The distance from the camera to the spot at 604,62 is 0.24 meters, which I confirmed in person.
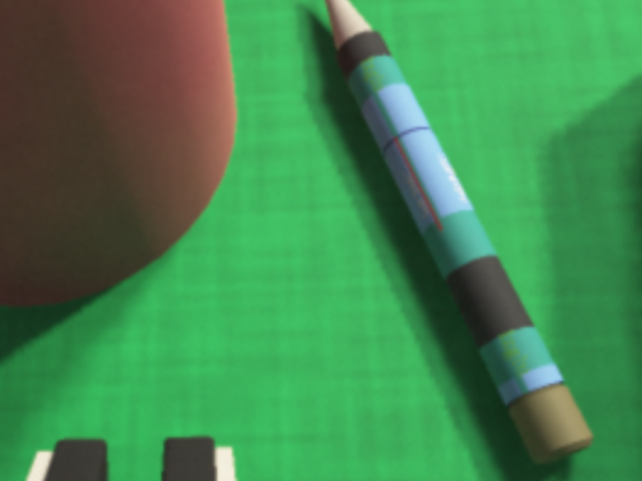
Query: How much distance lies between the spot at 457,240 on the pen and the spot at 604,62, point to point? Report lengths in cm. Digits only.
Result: 7.3
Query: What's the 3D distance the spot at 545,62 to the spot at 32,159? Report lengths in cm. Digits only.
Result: 14.5
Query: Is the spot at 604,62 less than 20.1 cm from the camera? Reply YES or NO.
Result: NO
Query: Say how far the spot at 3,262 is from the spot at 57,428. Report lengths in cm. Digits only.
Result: 4.3
